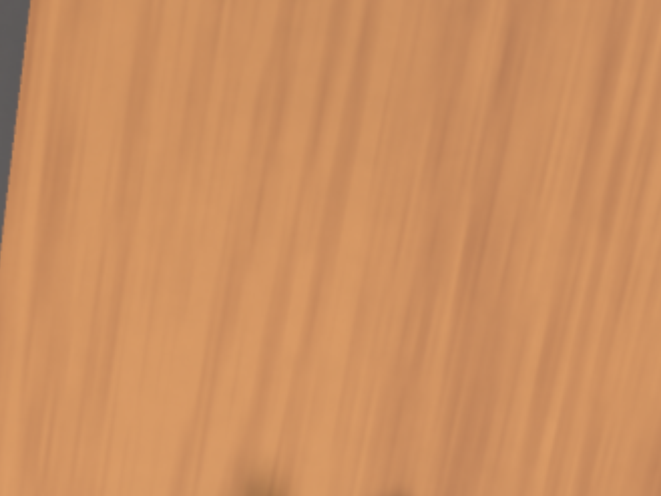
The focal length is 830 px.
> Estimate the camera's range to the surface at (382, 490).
22.3cm
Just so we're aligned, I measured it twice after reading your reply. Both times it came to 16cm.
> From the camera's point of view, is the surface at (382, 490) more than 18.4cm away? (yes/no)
no
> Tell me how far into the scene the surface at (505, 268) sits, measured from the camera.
15.7cm
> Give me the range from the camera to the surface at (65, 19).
15.7cm
